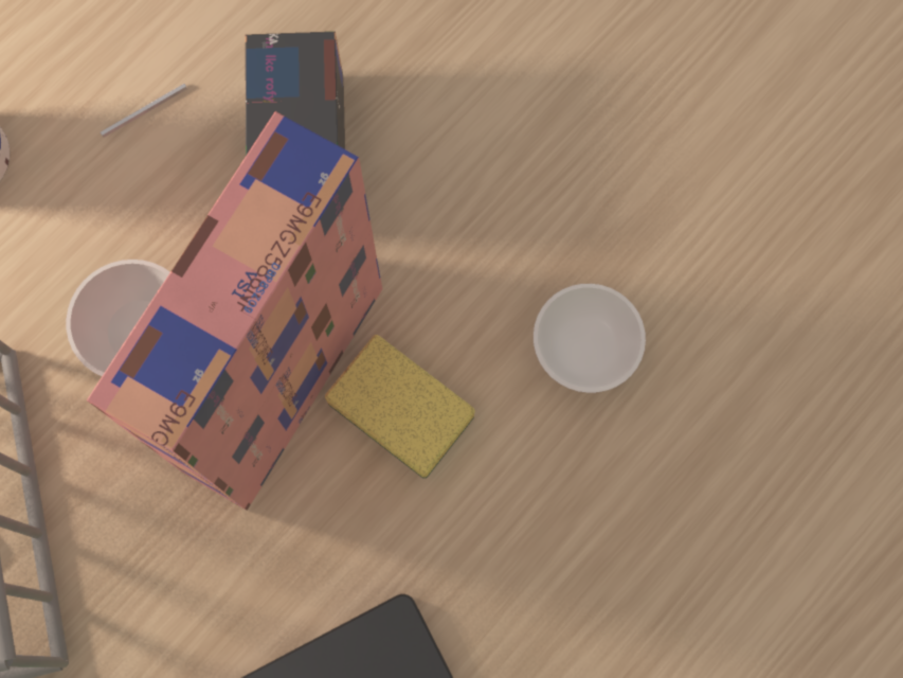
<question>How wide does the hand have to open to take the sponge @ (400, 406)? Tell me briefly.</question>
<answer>The sponge @ (400, 406): about 2.4 in.</answer>
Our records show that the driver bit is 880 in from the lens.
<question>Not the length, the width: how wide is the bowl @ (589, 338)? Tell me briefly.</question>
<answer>Something like 3.1 in.</answer>
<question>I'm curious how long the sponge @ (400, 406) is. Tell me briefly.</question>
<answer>Roughly 3.7 in at its longest.</answer>
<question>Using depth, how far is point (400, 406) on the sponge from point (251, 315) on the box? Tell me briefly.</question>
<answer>I get 9.9 in.</answer>
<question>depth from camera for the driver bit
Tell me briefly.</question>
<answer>That 880 in doesn't fit this picture. I'd estimate 40.8 in.</answer>
